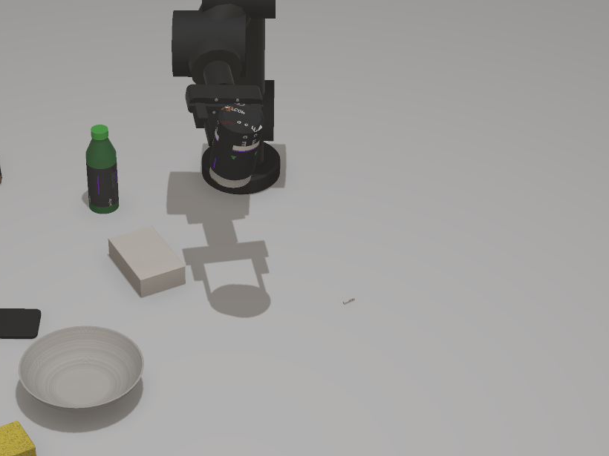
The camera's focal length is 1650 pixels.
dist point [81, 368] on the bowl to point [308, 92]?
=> Roughly 92 centimetres in a straight line.
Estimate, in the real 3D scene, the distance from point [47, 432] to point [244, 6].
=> Roughly 75 centimetres in a straight line.
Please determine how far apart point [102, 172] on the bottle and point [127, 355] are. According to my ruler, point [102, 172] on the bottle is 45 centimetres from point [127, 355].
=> 45 centimetres, going by the figure you gave.
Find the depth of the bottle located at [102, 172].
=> The depth is 302 centimetres.
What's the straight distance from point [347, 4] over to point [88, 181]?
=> I get 96 centimetres.
